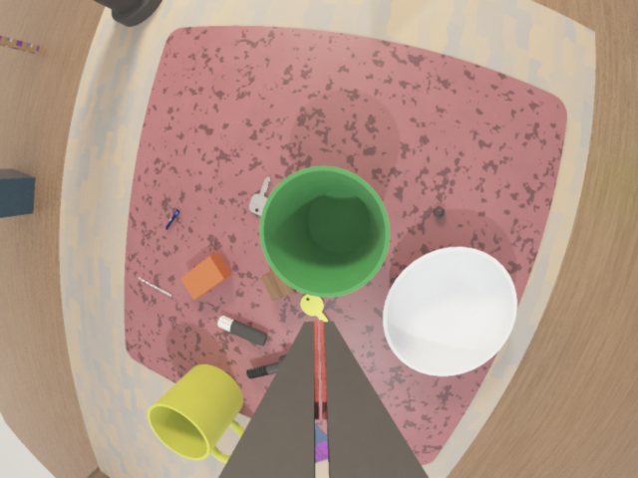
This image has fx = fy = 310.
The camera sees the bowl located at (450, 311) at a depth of 11in.
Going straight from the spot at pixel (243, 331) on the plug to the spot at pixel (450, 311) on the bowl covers 8in.
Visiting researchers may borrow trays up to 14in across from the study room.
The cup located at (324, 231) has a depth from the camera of 11in.
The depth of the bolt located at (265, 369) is 12in.
